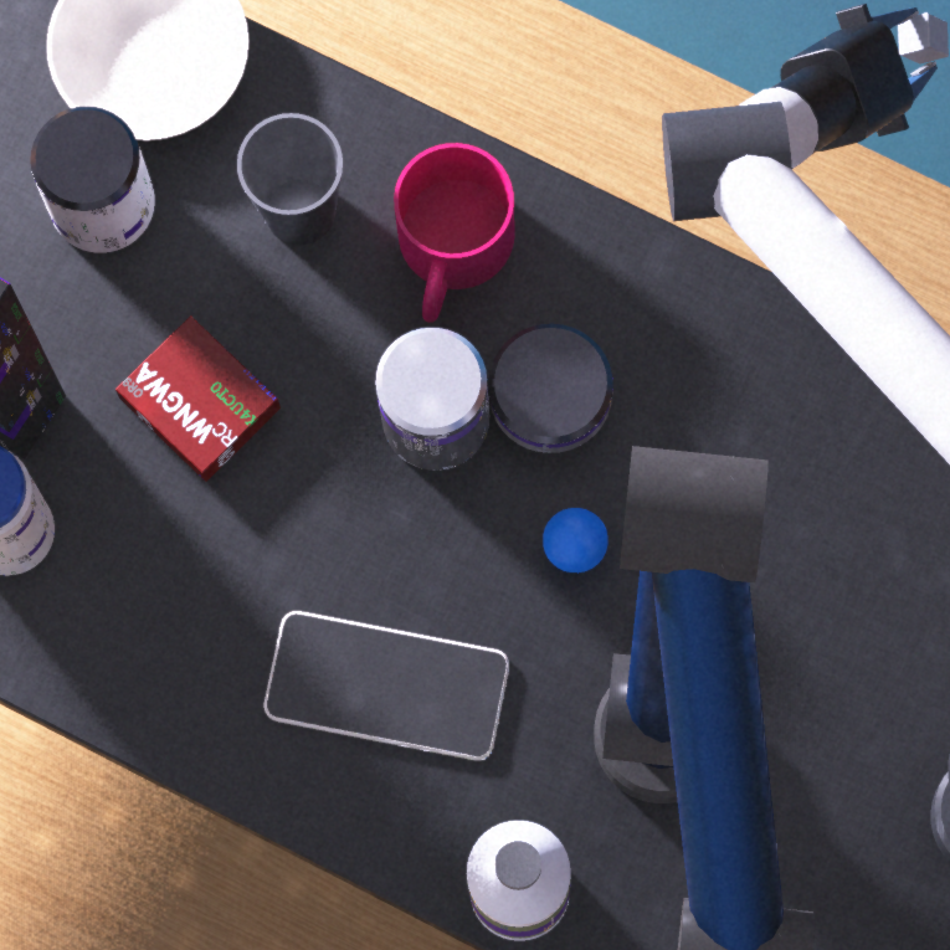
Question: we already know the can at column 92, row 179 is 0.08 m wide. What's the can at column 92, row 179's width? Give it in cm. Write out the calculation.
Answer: True size: about 8.0 cm (your figure)
No estimate is needed, so the answer is 8.0 cm.
